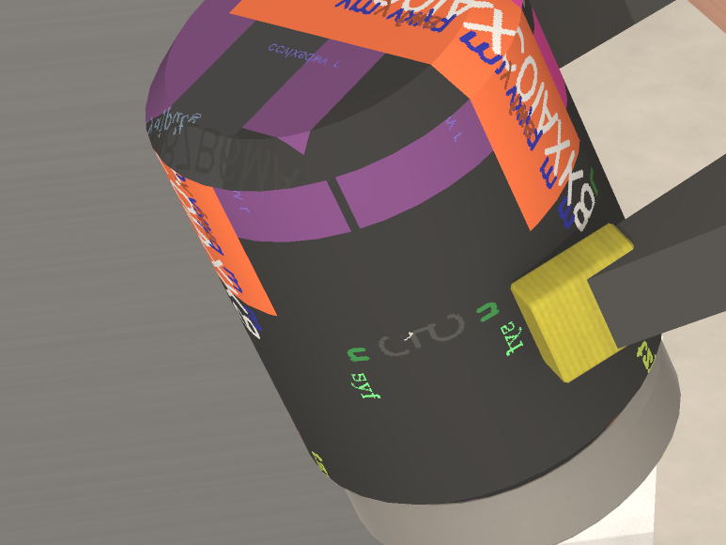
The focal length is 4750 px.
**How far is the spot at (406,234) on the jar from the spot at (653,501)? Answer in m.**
Somewhere around 1.008 m.

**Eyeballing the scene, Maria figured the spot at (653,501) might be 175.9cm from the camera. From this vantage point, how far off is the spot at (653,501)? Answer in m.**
It's about 1.776 m away.

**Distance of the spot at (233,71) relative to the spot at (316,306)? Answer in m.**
Approximately 0.042 m.

